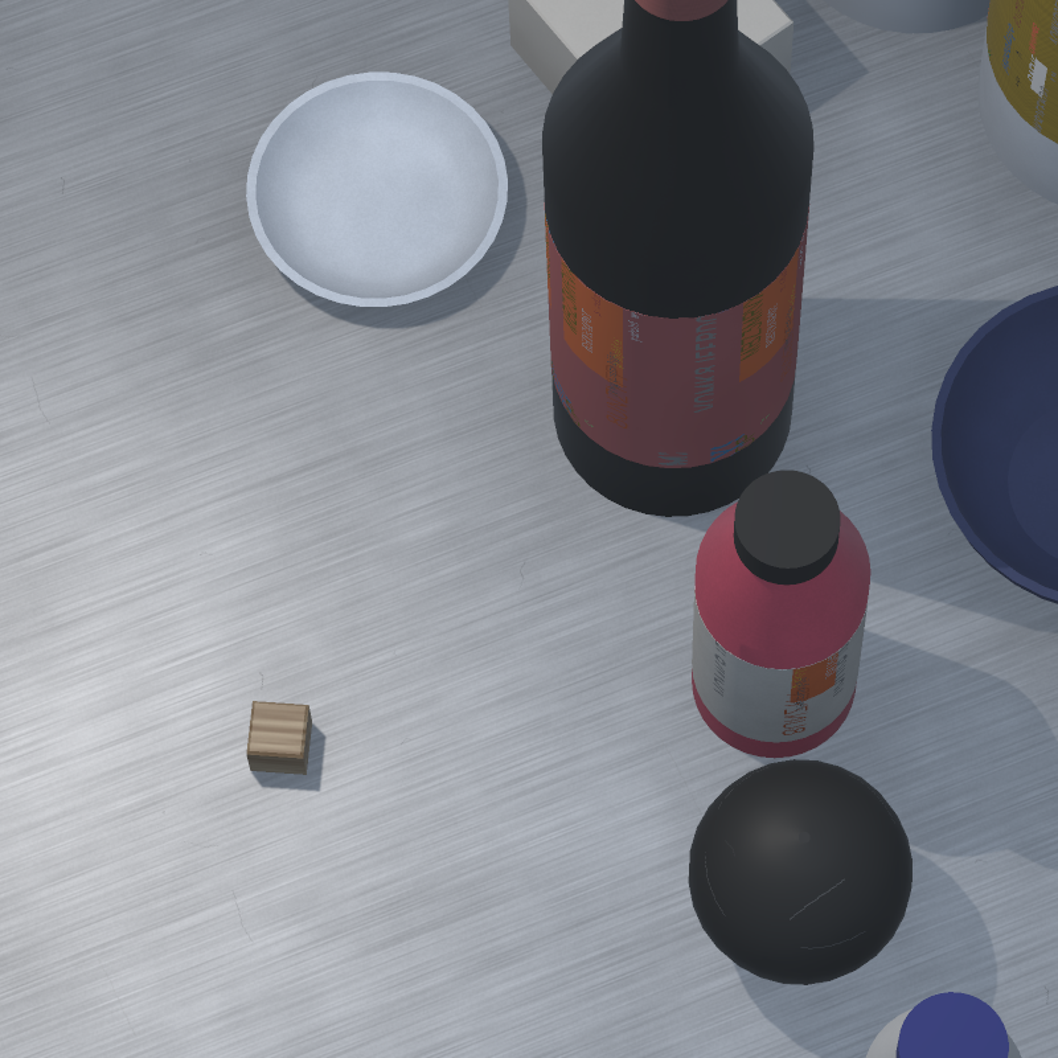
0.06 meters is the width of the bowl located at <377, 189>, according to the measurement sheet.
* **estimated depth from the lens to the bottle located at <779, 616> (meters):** 0.93
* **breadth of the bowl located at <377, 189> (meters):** 0.06
